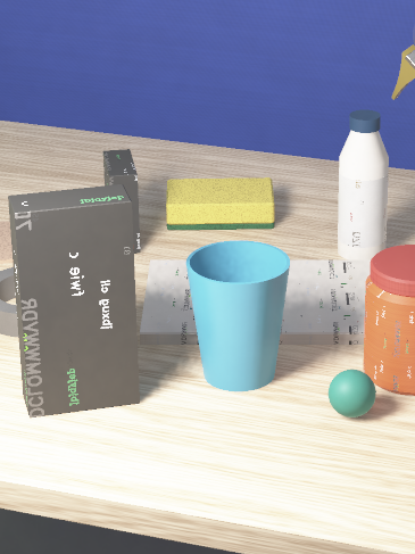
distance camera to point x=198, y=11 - 7 ft.
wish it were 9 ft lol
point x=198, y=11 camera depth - 7 ft.
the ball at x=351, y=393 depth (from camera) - 5 ft.
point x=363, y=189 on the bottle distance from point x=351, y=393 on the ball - 1 ft.
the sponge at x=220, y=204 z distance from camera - 6 ft.
